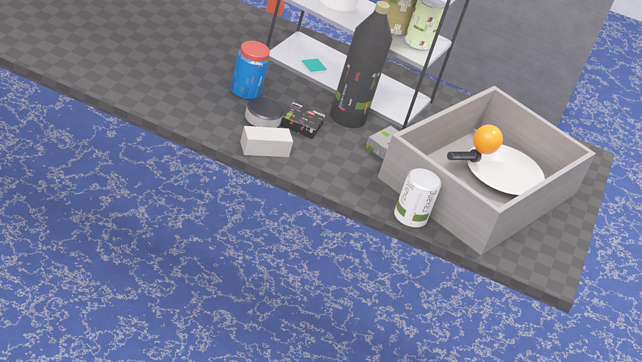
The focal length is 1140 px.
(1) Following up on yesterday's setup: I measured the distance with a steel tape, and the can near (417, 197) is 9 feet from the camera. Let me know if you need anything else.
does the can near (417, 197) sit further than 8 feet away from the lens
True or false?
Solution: True
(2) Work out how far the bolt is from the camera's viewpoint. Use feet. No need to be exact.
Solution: 10
